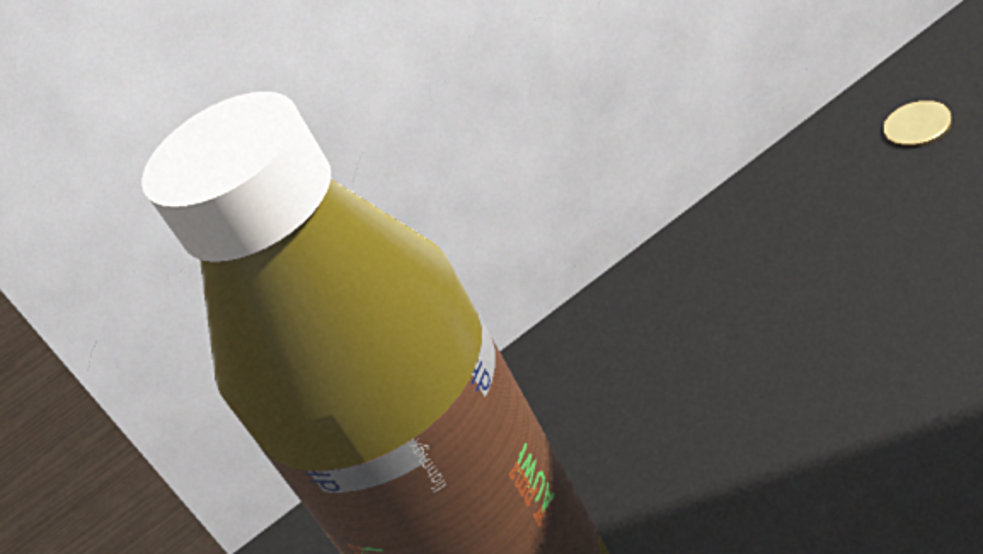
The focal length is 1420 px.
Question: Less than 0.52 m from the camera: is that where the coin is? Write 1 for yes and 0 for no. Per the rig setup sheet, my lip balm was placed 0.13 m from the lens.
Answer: 1

